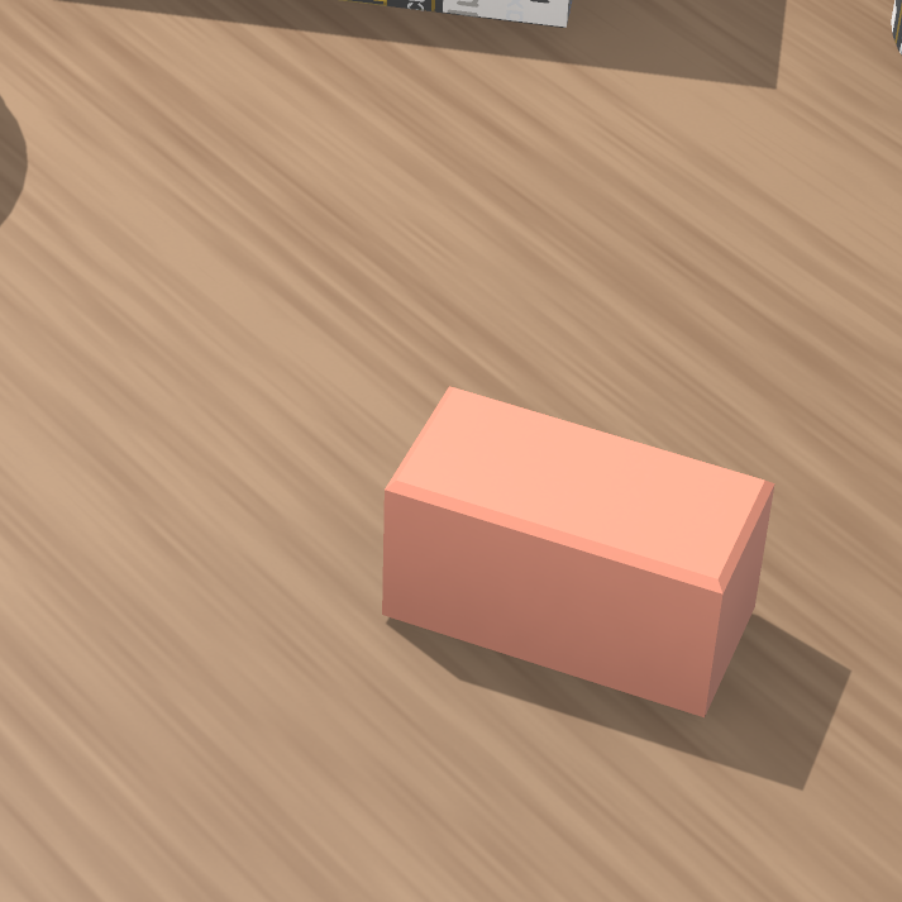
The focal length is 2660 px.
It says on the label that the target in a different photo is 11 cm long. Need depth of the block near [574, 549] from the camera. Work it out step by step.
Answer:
Physical size ≈ 6.3 cm
Endpoints: (385, 488), (754, 605)
Size in the image = √((754 − 385)² + (605 − 488)²) = 387 px
Distance = focal length × physical size / size in the image = 2660 × 6.3 / 387 = 43.3 cm
